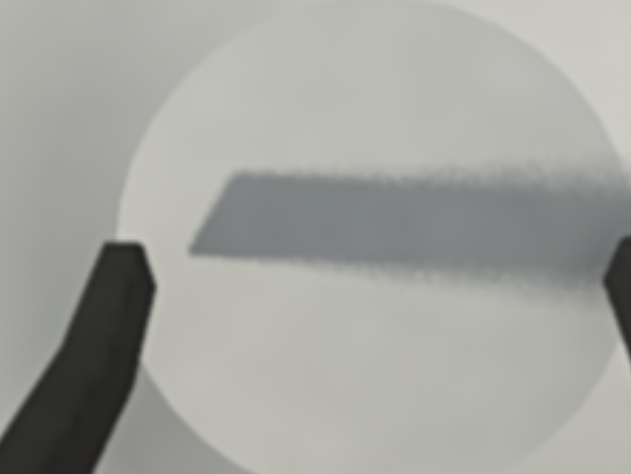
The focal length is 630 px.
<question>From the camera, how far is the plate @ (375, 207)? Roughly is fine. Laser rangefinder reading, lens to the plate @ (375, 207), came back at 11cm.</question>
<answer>11cm</answer>
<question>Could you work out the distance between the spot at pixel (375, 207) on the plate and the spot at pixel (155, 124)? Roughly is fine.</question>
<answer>4cm</answer>
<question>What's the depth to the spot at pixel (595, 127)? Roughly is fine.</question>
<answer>10cm</answer>
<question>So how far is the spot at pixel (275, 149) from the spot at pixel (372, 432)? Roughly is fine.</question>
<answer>6cm</answer>
